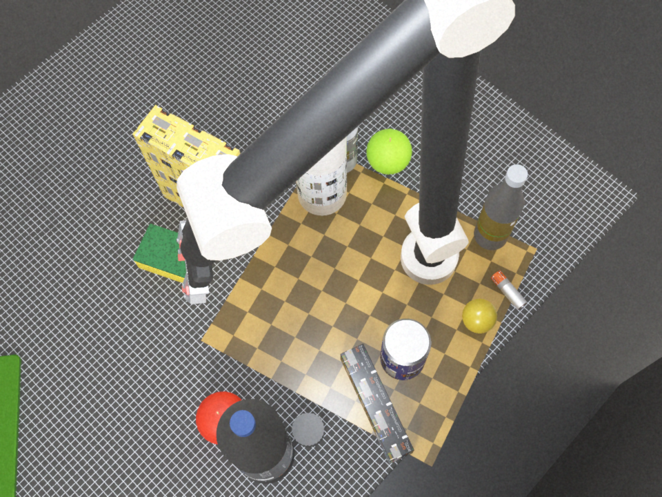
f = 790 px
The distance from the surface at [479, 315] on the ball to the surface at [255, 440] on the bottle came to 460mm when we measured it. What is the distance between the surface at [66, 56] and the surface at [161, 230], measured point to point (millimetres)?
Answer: 455mm
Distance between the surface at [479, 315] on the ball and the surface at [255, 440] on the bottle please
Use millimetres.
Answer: 460mm
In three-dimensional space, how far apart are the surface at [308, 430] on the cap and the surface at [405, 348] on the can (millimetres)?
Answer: 206mm
